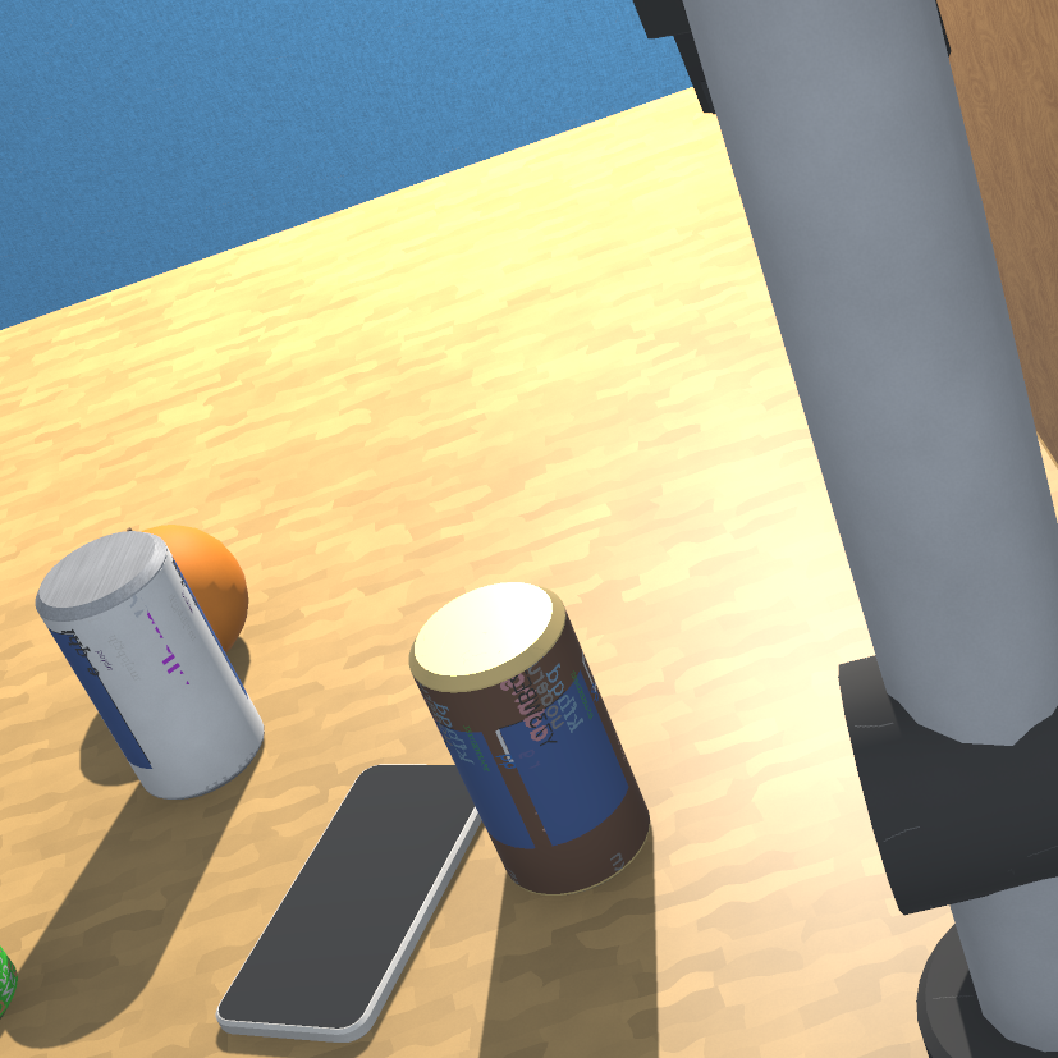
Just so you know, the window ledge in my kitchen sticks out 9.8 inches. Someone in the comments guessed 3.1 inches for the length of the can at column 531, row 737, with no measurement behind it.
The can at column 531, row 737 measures 2.5 inches across.
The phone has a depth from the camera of 32.5 inches.
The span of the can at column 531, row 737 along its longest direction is 5.2 inches.
